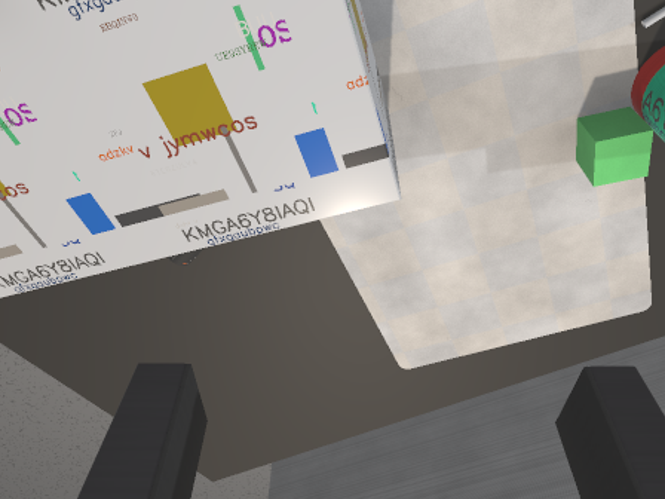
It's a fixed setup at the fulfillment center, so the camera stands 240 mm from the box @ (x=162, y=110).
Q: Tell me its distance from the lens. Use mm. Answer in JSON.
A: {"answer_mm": 240}
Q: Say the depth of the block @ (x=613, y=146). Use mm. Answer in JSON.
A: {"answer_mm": 328}
